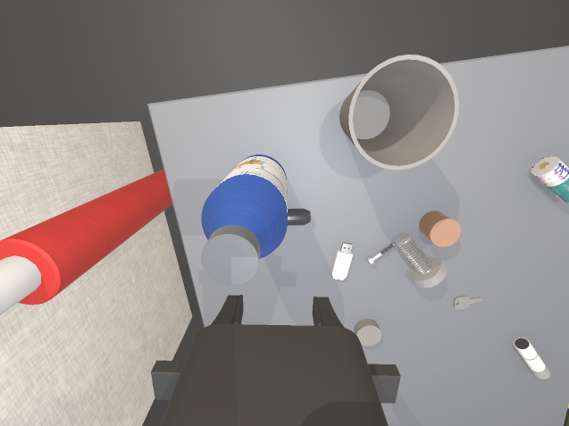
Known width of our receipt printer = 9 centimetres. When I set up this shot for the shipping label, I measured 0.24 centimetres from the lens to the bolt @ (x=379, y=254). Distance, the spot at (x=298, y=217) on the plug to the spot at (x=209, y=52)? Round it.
77 centimetres or so.
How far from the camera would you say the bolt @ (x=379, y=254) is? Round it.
About 36 centimetres, going by the photo. Is 0.24 centimetres a typo?
